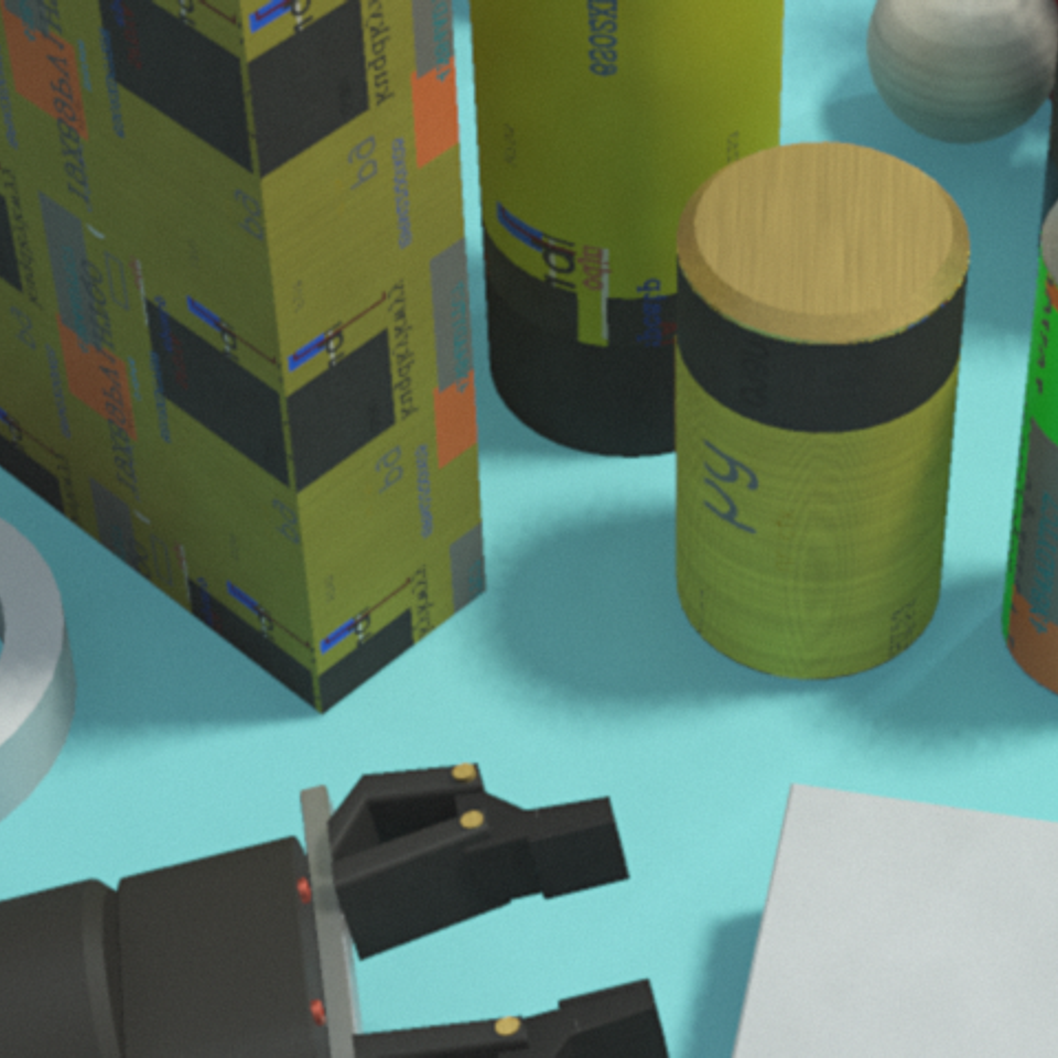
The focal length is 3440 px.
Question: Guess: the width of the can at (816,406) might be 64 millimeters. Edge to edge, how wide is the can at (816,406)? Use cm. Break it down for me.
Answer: Depth: about 79.4 cm
Endpoints: (677, 411), (955, 411)
Size in the image = 955 - 677 = 278 px
Physical size = depth * size in the image / focal length = 79.4 * 278 / 3440 = 6.4 cm
